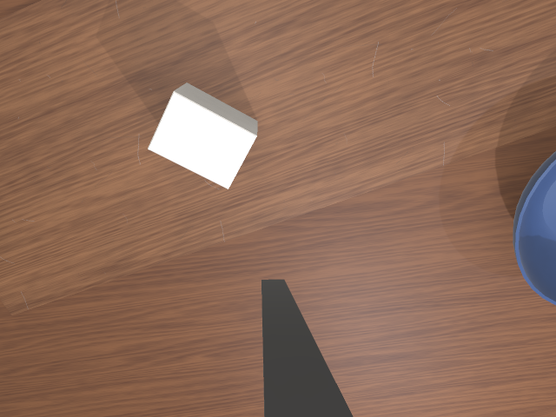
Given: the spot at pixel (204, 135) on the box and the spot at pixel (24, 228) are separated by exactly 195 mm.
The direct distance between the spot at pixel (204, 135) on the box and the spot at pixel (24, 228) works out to 195 mm.
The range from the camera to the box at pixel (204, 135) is 280 mm.
